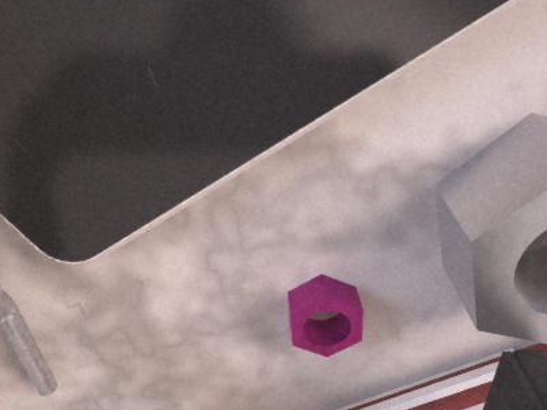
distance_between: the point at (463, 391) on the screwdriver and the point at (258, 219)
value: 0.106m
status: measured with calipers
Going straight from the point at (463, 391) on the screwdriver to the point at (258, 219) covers 0.106m.
